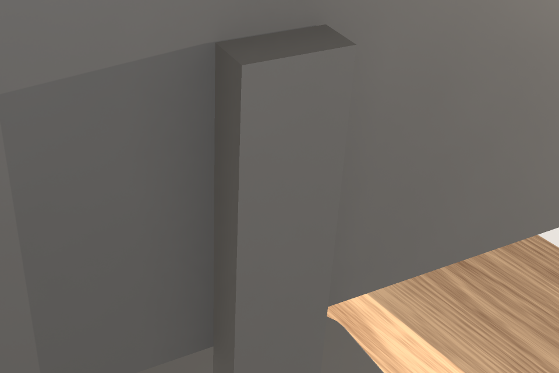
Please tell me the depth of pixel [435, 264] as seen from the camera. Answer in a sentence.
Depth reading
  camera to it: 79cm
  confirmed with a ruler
Pixel [435, 264] has a depth from the camera of 79cm.

